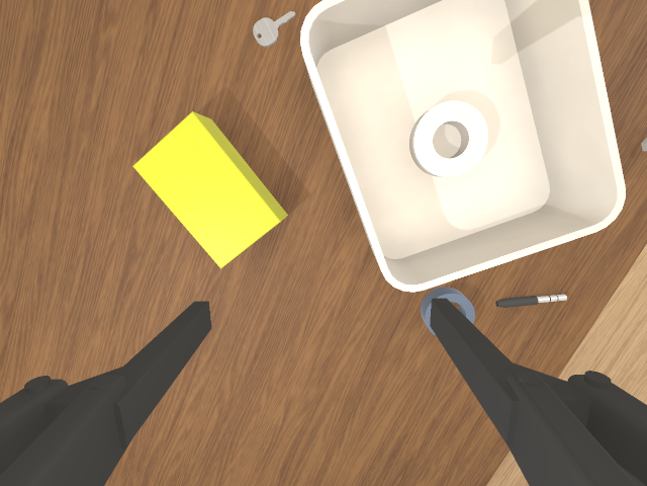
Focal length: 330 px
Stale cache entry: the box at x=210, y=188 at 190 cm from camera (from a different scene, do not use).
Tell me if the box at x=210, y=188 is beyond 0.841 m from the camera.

no

